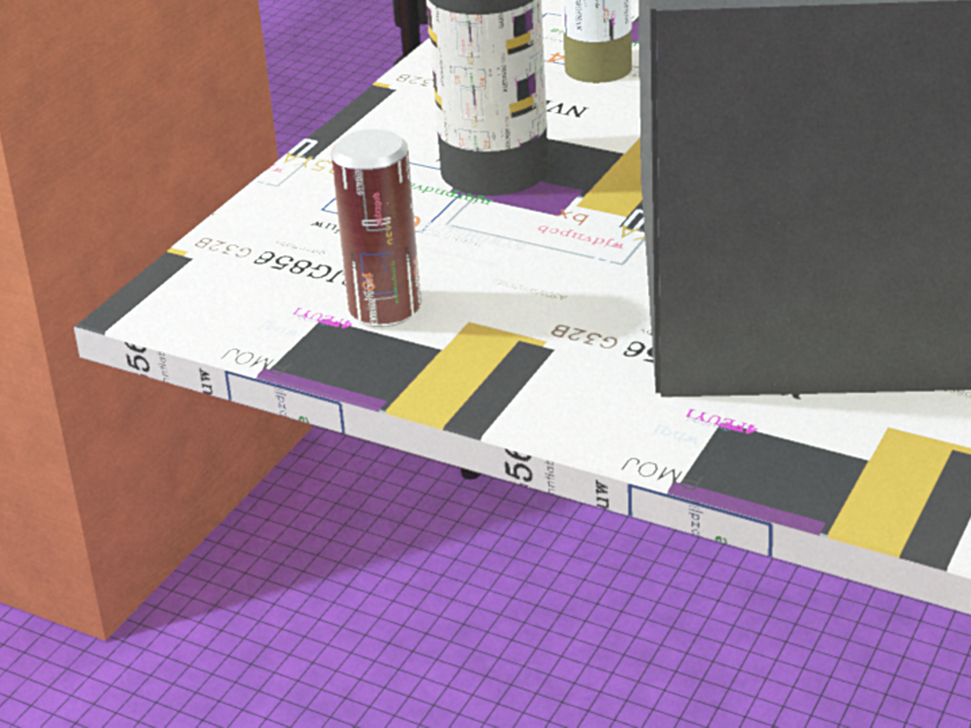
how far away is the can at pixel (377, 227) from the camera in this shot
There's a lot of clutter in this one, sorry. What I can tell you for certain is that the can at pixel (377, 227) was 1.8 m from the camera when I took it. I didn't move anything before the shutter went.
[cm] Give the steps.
Depth = 180.0 cm (given)
There's nothing to calculate: the depth is 180.0 cm.
